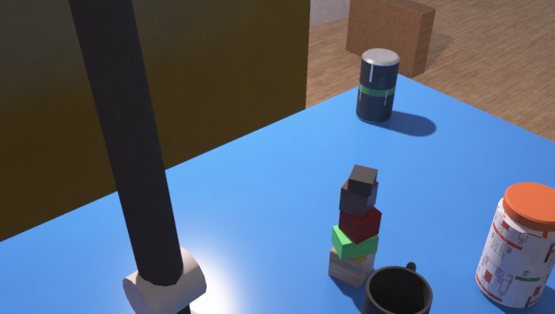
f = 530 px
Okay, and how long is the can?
0.132 meters
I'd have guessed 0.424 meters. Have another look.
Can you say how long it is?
0.132 meters
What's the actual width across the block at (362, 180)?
0.028 meters
